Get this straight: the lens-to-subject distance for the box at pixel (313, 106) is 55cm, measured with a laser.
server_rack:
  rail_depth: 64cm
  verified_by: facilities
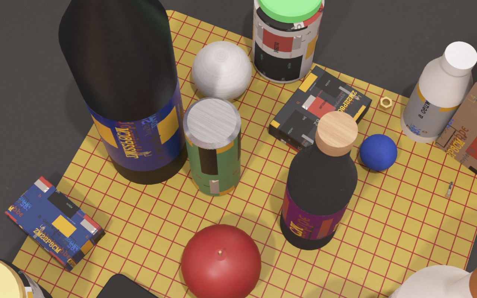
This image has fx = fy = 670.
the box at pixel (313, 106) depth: 55cm.
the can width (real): 3.8cm.
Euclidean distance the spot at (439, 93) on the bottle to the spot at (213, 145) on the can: 17.1cm.
